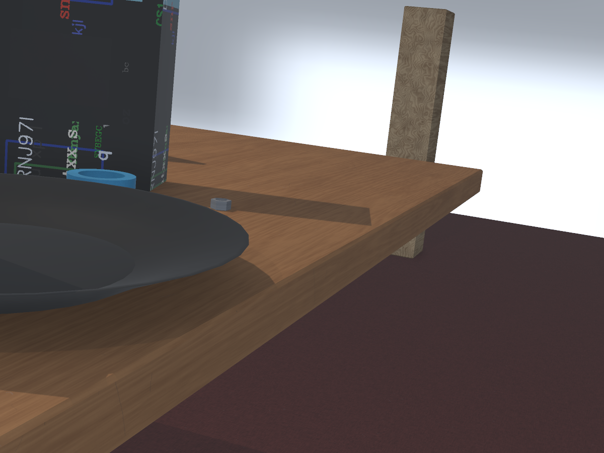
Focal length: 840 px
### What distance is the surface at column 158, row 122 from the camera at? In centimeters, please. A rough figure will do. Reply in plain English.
64 cm.

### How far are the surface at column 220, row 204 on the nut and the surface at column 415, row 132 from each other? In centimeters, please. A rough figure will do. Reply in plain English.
Estimated: 299 cm.

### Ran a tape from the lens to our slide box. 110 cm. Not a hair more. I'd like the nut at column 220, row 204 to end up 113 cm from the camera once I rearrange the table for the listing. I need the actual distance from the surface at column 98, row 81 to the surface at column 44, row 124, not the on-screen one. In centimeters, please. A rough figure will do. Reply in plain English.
Roughly 5 cm.

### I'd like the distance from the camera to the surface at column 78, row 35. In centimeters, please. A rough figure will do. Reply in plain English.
I'd estimate 62 cm.

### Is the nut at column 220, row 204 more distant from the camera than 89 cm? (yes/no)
no

